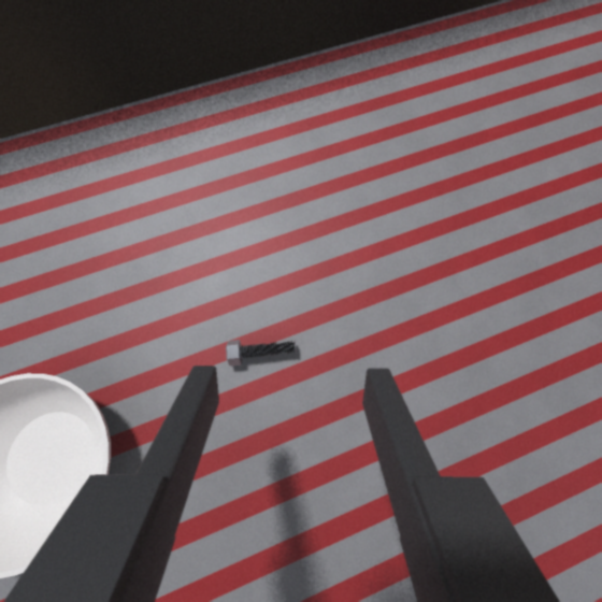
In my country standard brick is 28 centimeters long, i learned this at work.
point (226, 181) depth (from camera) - 31.8 centimeters
